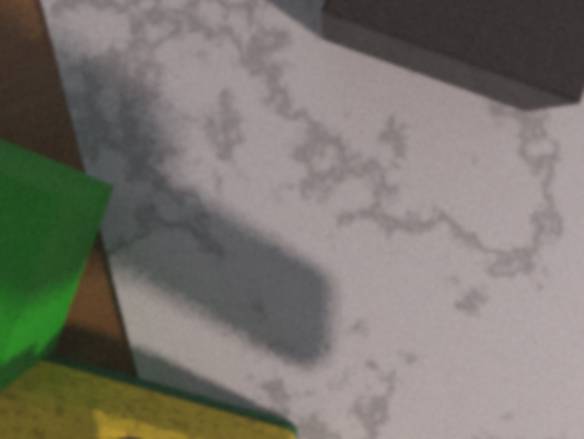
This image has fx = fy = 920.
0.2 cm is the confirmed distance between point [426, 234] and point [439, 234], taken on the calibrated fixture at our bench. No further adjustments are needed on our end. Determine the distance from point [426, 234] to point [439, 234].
0.2 cm
